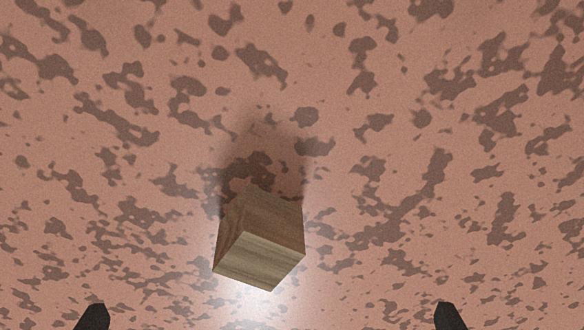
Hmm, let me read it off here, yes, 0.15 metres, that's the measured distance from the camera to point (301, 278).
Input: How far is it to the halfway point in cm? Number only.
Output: 7.5
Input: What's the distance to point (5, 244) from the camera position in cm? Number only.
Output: 13.4
